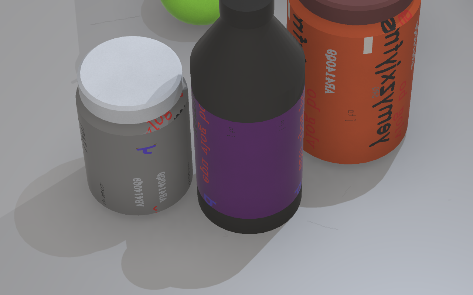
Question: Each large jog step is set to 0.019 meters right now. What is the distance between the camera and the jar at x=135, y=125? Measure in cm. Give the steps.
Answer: True span ≈ 6.5 cm
Edge pixels: (79, 130), (189, 120)
Span in the image = sqrt((189 - 79)^2 + (130 - 120)^2) = 110 px
Focal length ≈ 1440 px
Distance = focal length * true span / span in the image = 1440 * 6.5 / 110 = 85.1 cm
